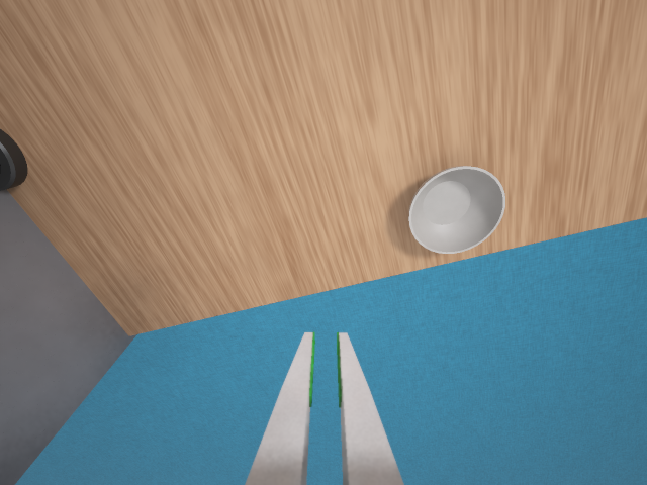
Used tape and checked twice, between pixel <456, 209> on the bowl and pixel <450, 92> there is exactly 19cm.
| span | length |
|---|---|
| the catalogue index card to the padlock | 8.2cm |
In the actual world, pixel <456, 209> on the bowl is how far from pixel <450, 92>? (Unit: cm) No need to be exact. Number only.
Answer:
19
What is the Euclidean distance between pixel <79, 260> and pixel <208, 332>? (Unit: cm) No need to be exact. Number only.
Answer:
130
